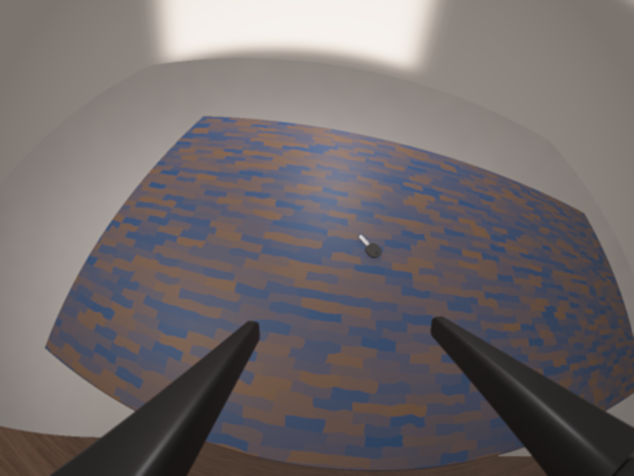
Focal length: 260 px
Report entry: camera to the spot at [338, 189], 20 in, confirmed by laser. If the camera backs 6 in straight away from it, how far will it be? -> 26 in
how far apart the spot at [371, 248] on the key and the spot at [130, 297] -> 15.9 in
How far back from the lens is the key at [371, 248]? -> 16.6 in
